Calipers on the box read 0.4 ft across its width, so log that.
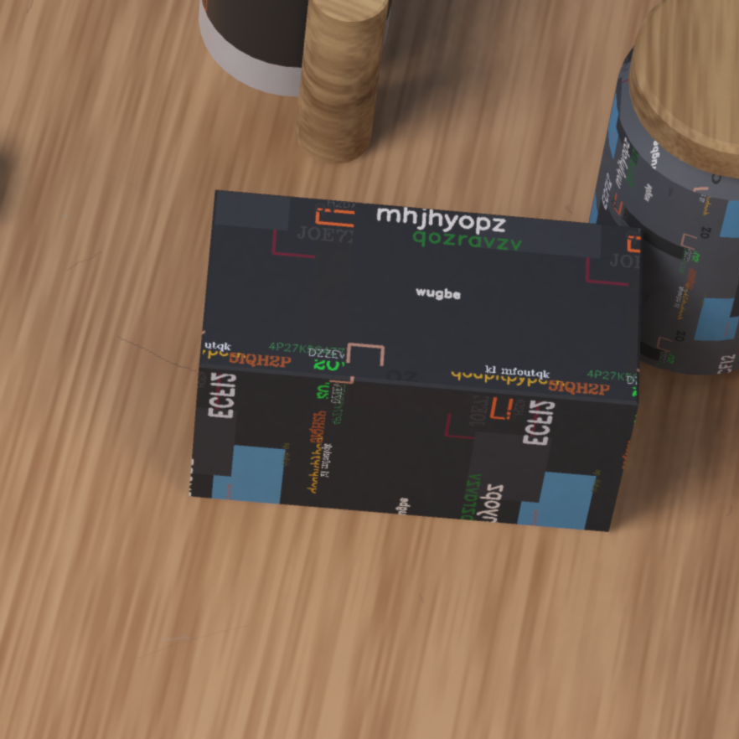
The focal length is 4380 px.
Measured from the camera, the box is 4 ft away.
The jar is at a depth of 4 ft.
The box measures 0.4 ft across.
